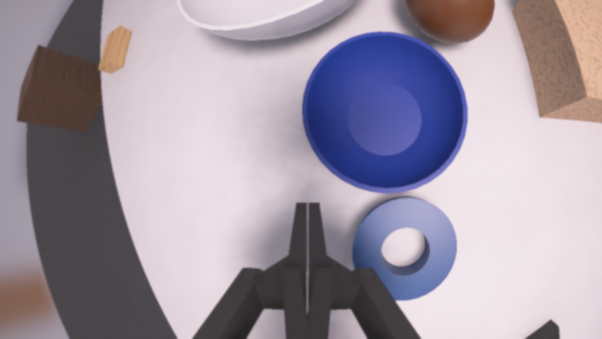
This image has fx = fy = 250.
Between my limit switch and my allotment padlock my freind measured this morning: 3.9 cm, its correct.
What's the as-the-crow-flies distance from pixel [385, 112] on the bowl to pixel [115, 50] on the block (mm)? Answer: 345mm.
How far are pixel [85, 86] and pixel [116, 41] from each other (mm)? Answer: 1613mm.
